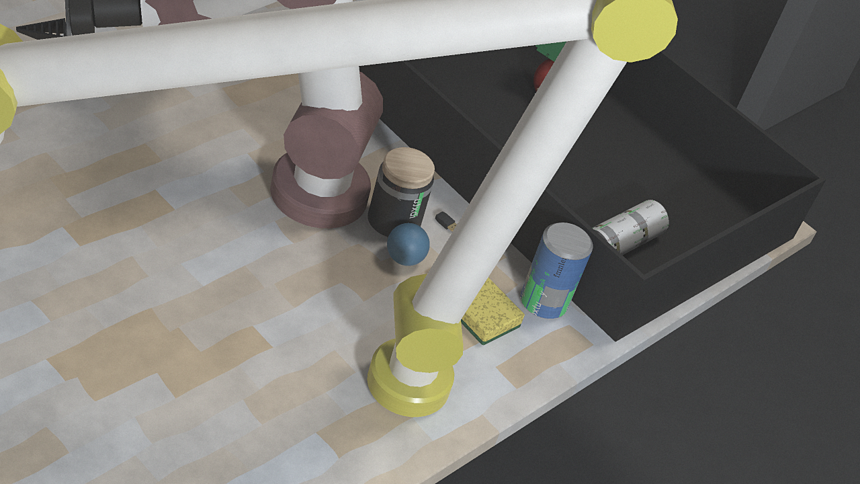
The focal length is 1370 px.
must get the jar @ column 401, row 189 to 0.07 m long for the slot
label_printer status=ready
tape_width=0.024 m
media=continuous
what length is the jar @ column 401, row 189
0.11 m

